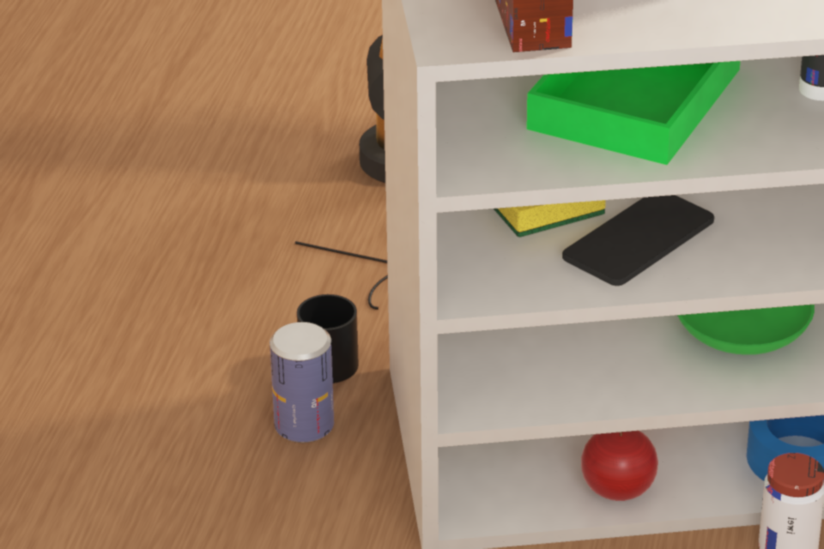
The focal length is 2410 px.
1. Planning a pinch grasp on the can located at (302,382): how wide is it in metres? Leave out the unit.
0.06
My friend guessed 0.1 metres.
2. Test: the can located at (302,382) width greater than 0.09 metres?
no
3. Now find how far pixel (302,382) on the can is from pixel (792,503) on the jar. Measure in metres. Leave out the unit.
0.54
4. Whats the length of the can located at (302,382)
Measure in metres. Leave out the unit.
0.13
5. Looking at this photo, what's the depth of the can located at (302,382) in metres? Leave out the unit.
2.59
